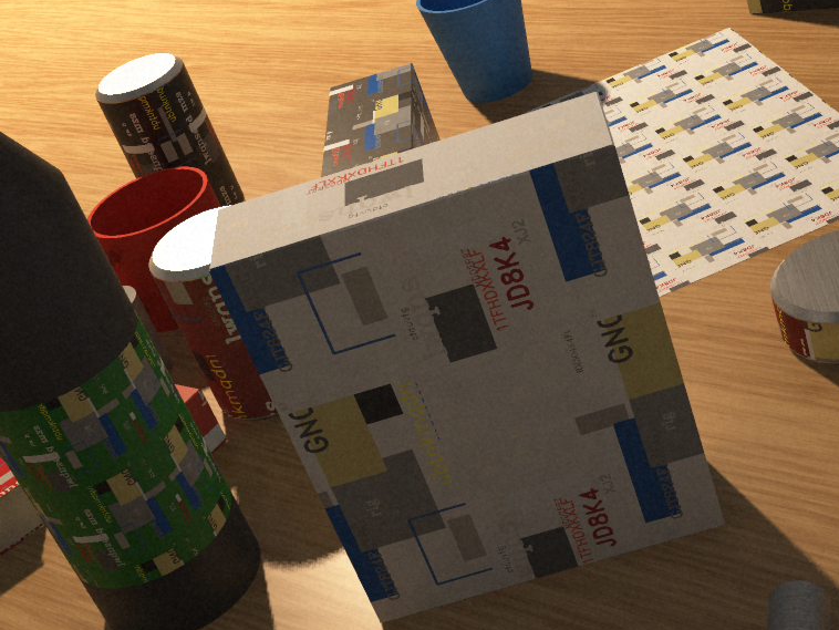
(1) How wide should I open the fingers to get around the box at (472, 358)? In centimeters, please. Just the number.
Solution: 17.3
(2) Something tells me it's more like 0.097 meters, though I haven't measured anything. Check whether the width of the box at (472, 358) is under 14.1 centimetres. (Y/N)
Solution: N
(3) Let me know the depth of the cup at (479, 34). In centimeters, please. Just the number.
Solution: 115.1
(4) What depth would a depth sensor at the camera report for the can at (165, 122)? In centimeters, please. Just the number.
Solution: 109.6
